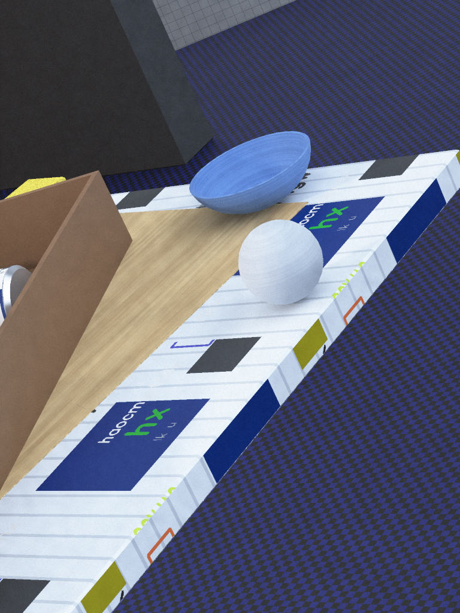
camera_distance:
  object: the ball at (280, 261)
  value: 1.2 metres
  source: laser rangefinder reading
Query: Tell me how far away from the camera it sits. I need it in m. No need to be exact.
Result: 1.2 metres.
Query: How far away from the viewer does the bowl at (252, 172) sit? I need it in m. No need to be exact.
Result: 1.4 metres.
